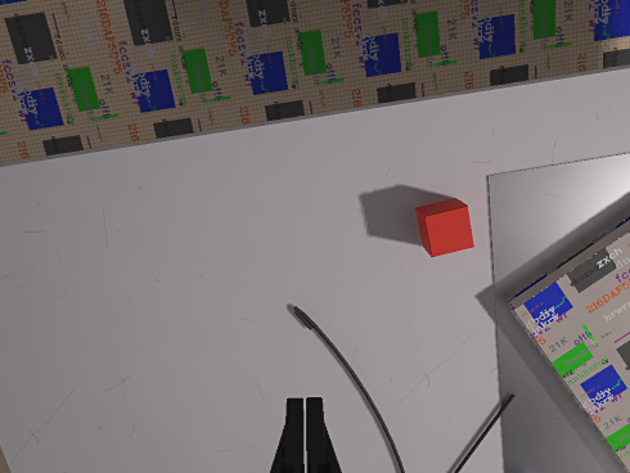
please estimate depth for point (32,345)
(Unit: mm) 397 millimeters
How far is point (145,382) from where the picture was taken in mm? 407 millimeters
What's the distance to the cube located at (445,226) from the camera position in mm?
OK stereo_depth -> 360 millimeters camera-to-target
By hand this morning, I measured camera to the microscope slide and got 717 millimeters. 360 millimeters
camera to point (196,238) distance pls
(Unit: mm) 391 millimeters
